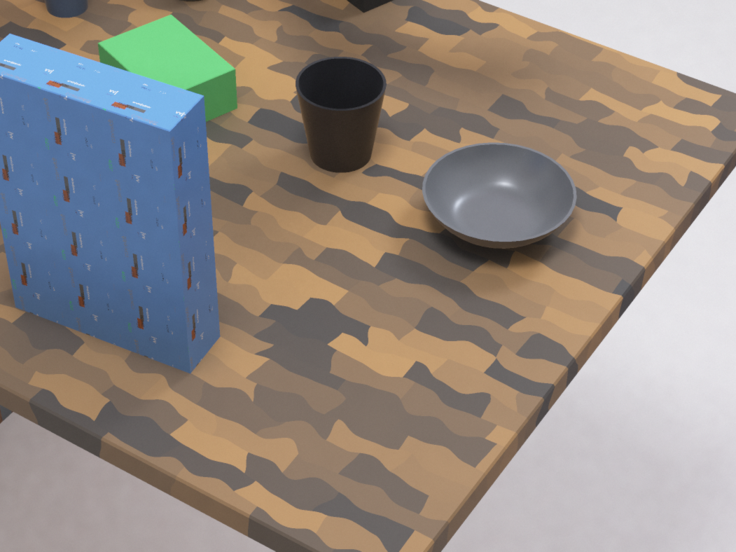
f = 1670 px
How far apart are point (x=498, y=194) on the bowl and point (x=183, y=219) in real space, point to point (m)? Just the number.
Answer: 0.41
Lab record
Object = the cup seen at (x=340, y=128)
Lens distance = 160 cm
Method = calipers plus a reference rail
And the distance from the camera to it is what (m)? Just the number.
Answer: 1.6
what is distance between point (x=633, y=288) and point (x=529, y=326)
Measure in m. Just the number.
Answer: 0.12
